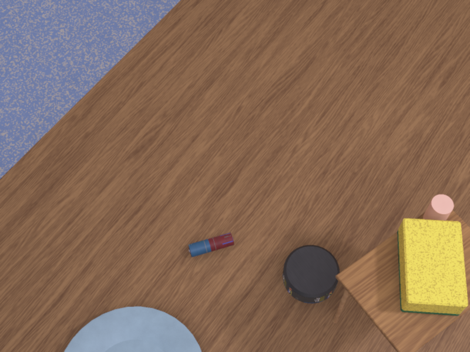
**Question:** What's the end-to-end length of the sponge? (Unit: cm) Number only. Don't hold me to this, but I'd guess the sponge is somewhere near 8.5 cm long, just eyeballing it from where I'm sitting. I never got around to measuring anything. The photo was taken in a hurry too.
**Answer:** 11.4

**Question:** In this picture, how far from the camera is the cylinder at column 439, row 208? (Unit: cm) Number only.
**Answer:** 83.6

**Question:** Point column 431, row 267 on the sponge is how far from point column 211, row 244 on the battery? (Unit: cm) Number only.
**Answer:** 37.2

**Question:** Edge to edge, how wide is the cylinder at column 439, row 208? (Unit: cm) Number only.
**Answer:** 2.6

